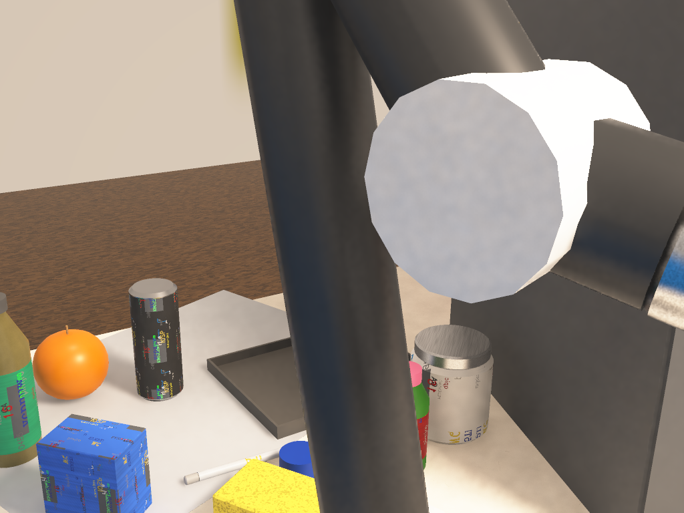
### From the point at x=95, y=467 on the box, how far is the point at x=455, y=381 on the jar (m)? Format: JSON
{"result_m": 0.353}

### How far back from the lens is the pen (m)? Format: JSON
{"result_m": 0.78}

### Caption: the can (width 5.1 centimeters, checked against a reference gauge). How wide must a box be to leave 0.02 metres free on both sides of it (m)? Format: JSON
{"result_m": 0.091}

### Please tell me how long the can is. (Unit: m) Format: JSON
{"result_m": 0.14}

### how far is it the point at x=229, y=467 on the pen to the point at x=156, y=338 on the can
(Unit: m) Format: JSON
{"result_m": 0.179}

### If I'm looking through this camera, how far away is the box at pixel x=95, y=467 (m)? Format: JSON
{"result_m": 0.673}

